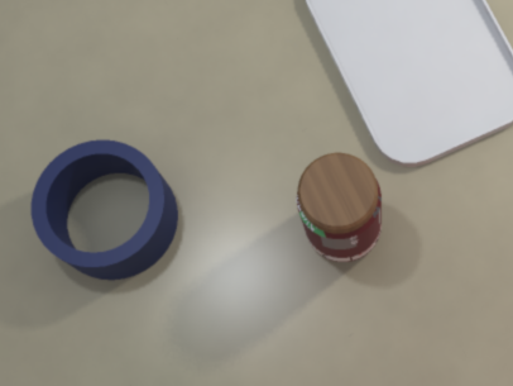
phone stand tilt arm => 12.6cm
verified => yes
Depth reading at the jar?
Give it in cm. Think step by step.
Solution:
Actual span ≈ 5.7 cm
Endpoints: (297, 207), (380, 207)
Span in the image = 380 - 297 = 83 px
Focal length ≈ 910 px
Distance from the camera = focal length × actual span / span in the image = 910 × 5.7 / 83 = 62.5 cm
